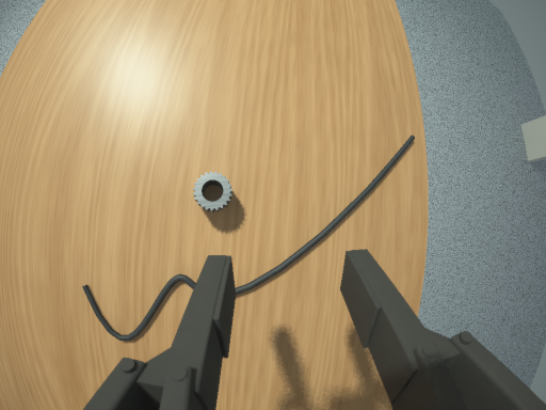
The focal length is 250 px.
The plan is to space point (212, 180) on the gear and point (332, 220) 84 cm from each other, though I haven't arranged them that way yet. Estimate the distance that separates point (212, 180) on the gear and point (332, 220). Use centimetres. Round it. roughly 11 cm
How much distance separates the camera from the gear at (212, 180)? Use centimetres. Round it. roughly 18 cm
